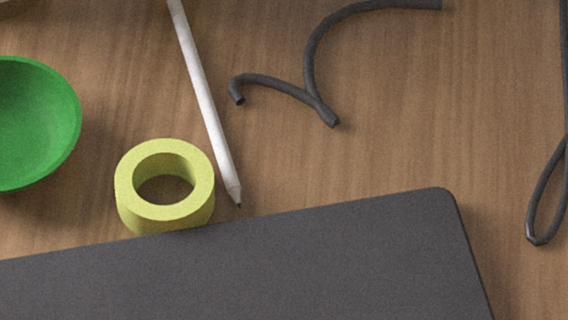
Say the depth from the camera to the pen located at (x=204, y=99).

The camera is separated from the pen located at (x=204, y=99) by 879 millimeters.

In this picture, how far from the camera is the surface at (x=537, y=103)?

The distance from the camera to the surface at (x=537, y=103) is 891 millimeters.

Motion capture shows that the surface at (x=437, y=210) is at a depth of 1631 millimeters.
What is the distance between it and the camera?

Measured from the camera, the surface at (x=437, y=210) is 1631 millimeters away.

